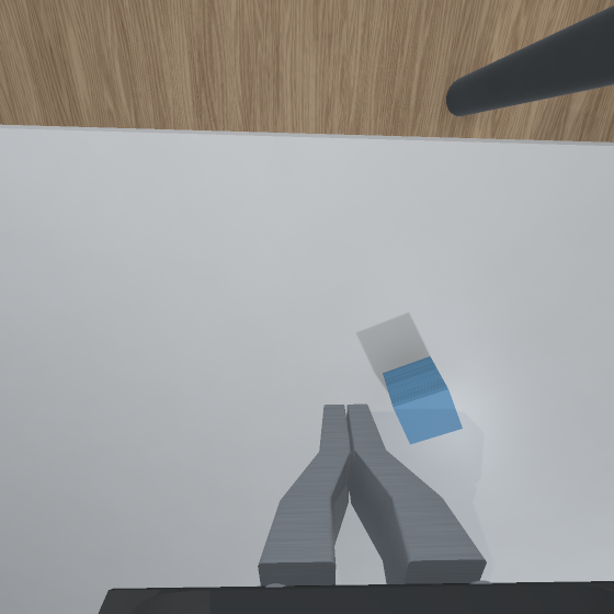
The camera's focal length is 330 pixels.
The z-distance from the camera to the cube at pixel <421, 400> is 0.227 metres.
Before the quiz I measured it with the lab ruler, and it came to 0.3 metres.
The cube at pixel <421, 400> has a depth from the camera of 0.3 metres.
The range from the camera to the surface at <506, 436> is 0.386 metres.
